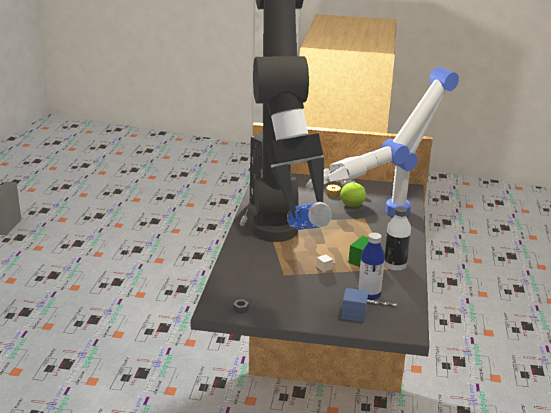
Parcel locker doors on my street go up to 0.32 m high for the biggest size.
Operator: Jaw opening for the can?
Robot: 0.05 m
